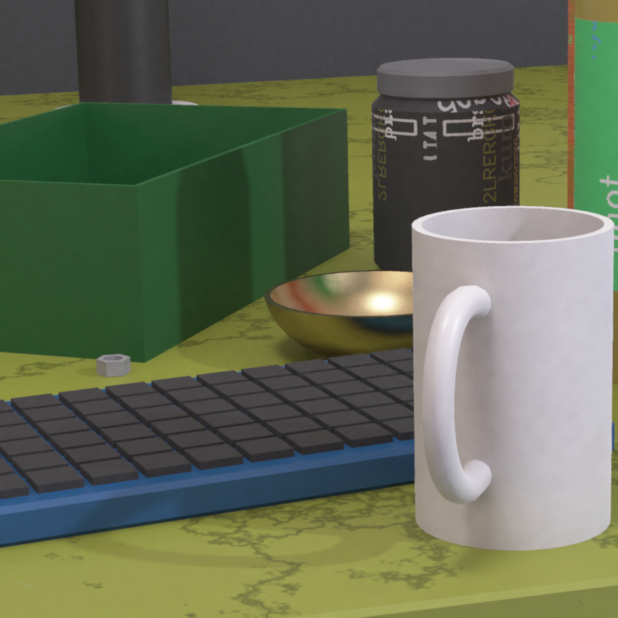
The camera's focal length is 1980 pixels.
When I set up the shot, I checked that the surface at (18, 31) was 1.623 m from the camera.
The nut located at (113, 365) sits 0.738 m from the camera.
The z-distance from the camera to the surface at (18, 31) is 1.623 m.
